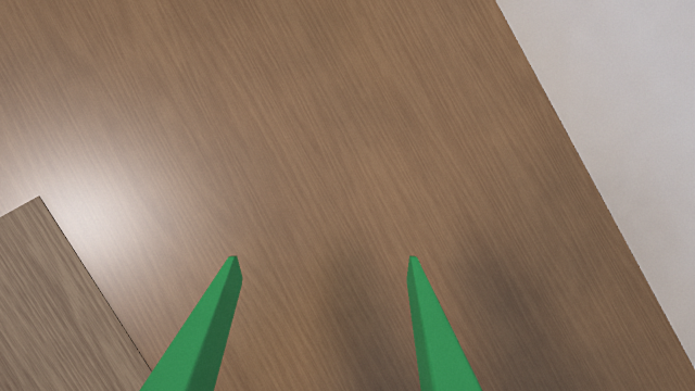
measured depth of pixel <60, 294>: 19.3 centimeters
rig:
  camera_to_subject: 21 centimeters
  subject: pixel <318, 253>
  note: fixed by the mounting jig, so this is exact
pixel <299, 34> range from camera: 21.7 centimeters
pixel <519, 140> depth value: 23 centimeters
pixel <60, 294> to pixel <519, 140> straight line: 25.6 centimeters
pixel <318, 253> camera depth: 21 centimeters
